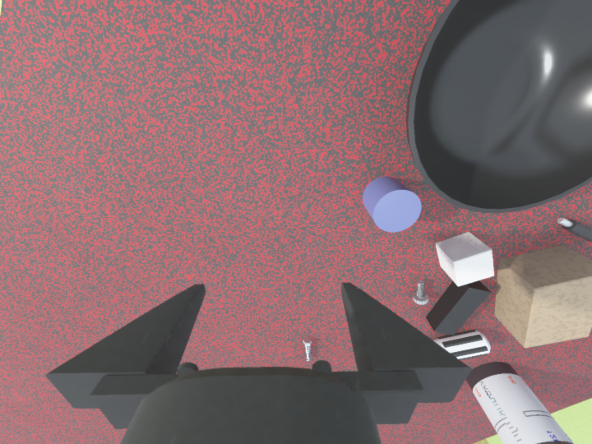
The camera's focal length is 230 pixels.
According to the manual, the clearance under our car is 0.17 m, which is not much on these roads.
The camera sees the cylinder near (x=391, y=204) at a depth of 0.165 m.
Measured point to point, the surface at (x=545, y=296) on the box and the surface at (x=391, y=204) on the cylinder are 0.164 m apart.
